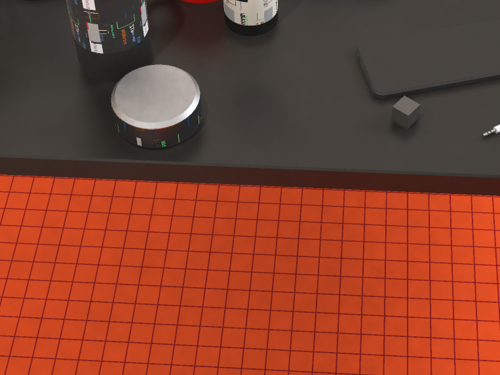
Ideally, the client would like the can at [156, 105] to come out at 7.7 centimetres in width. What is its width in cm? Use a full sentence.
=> The span of the can at [156, 105] from edge to edge is 8.4 centimetres.
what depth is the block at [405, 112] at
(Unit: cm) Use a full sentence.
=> Measured from the camera, the block at [405, 112] is 115.7 centimetres away.
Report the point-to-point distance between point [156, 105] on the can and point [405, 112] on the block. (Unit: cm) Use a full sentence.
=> Between point [156, 105] on the can and point [405, 112] on the block, the distance is 23.6 centimetres.
